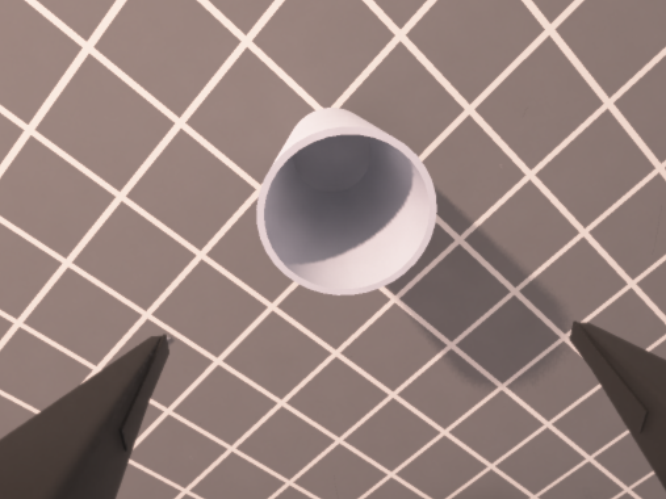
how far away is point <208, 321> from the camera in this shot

347 mm

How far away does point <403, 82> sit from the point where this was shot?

290 mm

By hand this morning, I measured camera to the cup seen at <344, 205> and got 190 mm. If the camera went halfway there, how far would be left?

95 mm

